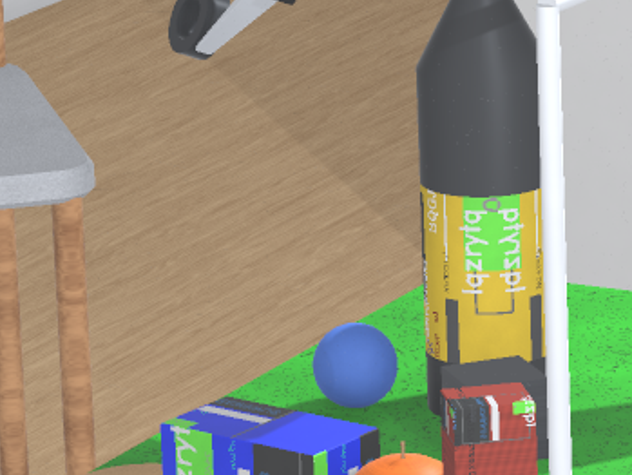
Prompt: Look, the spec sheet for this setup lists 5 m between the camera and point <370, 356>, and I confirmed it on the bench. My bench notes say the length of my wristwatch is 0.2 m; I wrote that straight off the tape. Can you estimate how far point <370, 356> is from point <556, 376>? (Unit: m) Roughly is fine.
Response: 0.4 m

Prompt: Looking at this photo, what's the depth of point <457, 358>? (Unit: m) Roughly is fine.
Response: 5 m

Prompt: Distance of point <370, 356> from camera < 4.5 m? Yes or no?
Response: no

